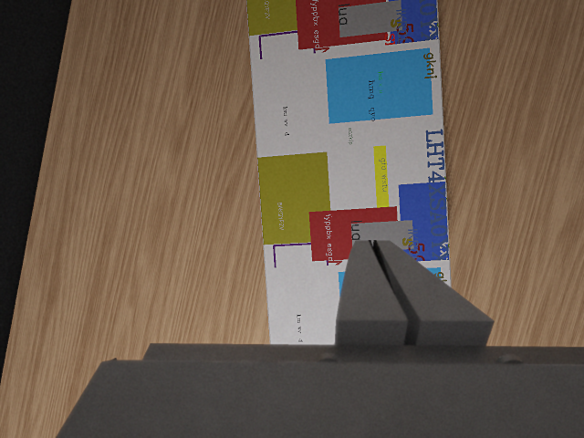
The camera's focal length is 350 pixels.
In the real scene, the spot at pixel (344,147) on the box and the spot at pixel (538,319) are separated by 181 mm, point to point.
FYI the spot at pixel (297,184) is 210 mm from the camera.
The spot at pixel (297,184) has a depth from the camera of 210 mm.
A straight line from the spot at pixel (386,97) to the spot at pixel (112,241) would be 231 mm long.
